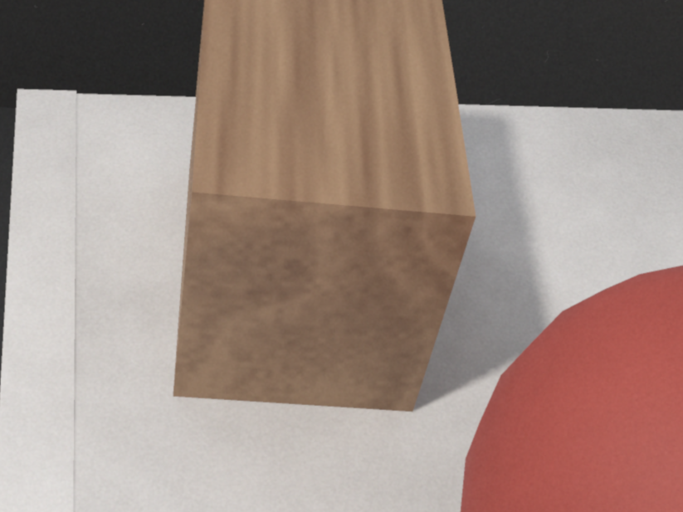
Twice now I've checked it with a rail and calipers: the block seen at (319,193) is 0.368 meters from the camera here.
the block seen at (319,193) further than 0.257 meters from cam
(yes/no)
yes
